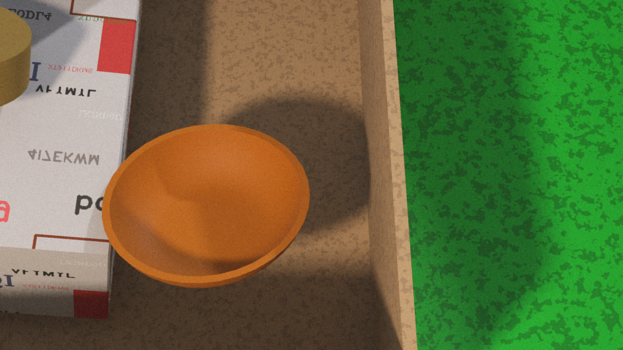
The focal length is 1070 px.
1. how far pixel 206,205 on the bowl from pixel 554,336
About 0.163 m
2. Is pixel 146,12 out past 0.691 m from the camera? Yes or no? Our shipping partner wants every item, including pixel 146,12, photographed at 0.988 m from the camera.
No
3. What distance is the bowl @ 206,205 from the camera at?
About 0.429 m
